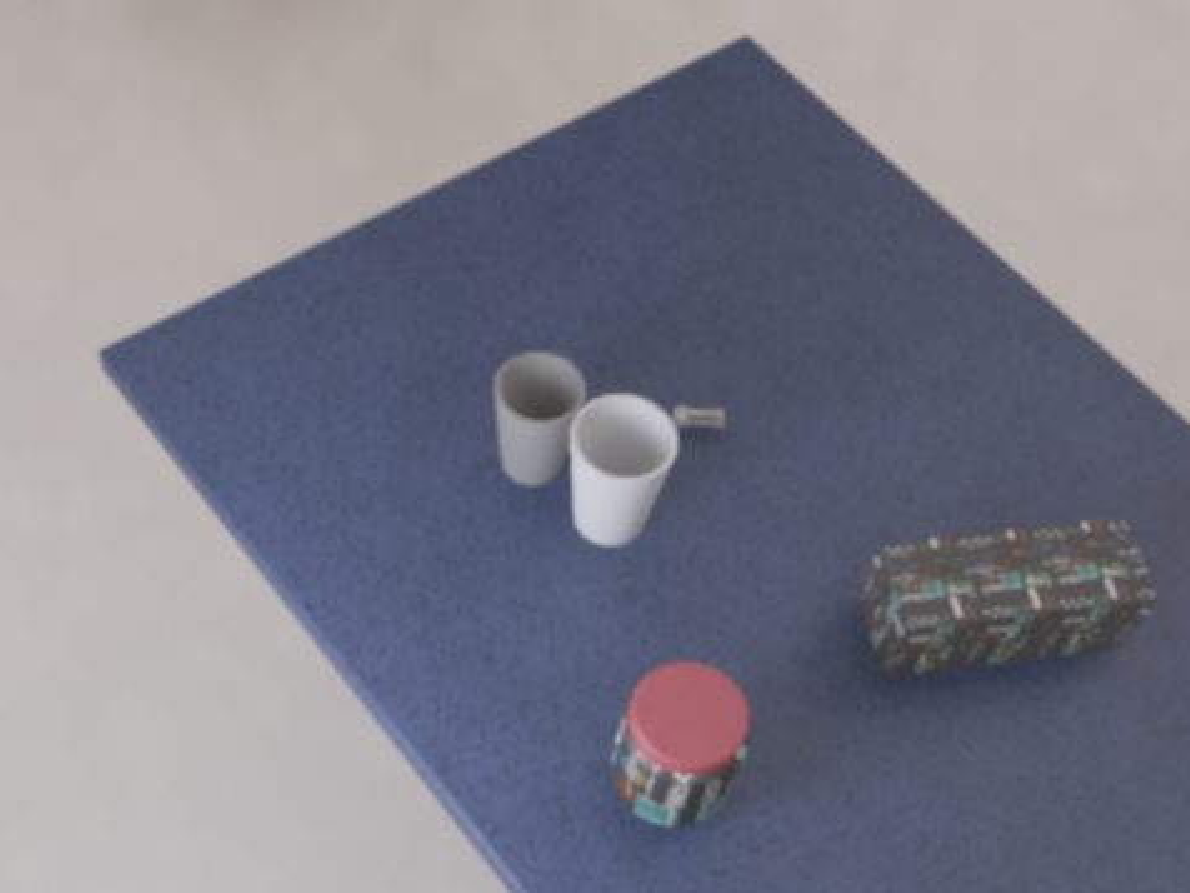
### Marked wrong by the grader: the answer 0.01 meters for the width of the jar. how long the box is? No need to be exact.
roughly 0.21 meters

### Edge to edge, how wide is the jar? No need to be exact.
roughly 0.08 meters

